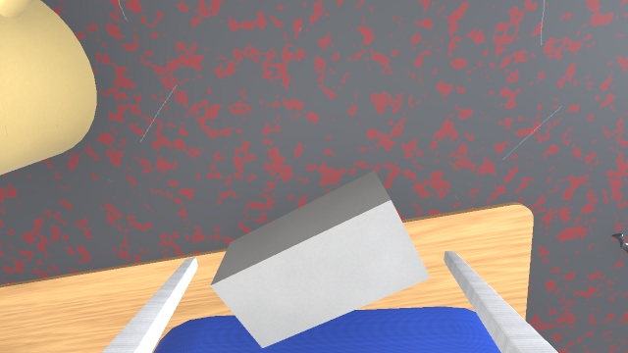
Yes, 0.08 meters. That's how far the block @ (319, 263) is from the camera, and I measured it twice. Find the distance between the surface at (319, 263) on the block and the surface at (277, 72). approx. 0.05 meters
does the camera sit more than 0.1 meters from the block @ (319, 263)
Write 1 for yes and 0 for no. 0
